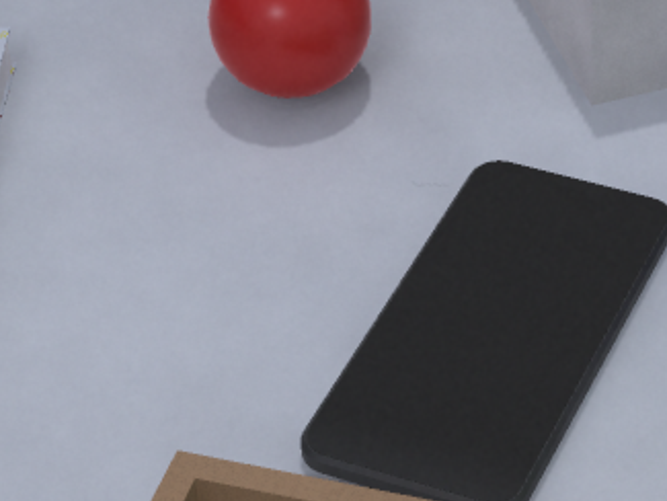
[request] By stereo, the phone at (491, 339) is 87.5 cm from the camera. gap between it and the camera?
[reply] 87.5 cm.
